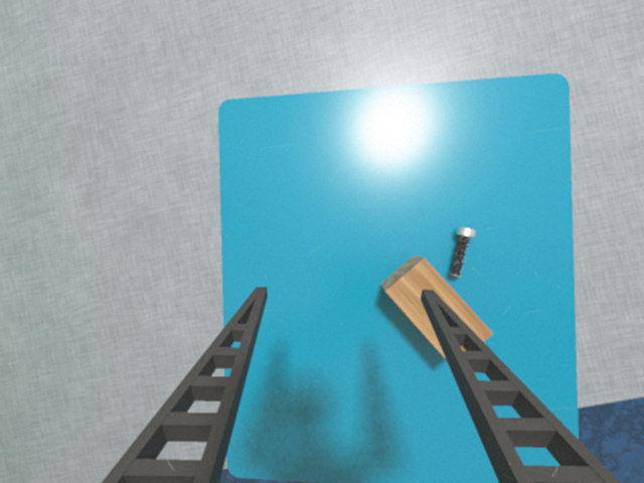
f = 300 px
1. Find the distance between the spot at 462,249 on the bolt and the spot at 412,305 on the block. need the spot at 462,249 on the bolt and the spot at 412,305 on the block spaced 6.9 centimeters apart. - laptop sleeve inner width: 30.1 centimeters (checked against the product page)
Around 7.1 centimeters.
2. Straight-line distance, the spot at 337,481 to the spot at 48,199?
Around 39.9 centimeters.
